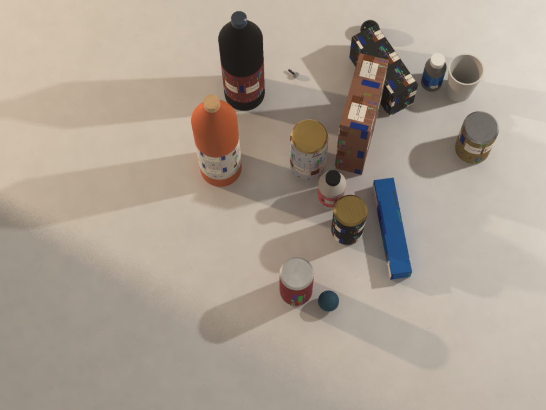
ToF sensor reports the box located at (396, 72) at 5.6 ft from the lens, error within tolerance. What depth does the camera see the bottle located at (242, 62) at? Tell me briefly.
That's 5.3 ft.

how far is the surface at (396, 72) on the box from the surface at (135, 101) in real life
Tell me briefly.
It comes to 1.5 ft.

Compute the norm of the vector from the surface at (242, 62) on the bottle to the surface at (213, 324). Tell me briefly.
It comes to 1.4 ft.

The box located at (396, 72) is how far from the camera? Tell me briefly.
Using the given value, 5.6 ft.

